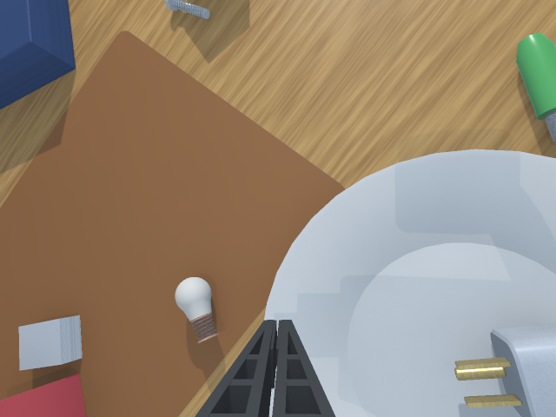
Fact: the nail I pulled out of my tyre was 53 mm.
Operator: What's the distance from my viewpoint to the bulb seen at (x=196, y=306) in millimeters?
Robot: 174 mm.
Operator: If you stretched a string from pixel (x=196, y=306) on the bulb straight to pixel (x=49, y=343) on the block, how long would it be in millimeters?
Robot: 107 mm.
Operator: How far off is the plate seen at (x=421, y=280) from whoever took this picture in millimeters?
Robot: 153 mm.
